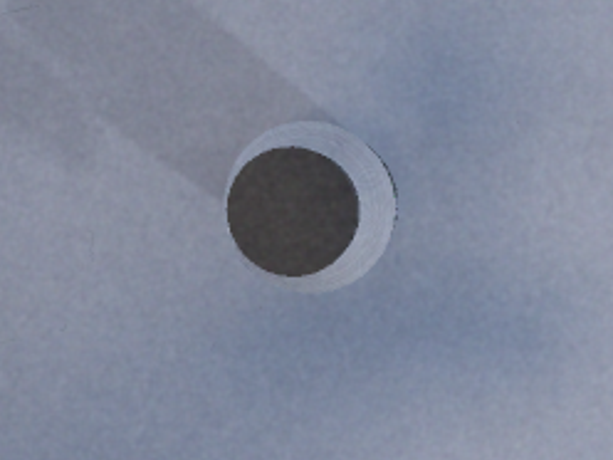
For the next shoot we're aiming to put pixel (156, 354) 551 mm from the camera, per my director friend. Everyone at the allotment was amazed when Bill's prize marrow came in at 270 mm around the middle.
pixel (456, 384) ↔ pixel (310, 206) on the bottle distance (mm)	129
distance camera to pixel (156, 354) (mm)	286
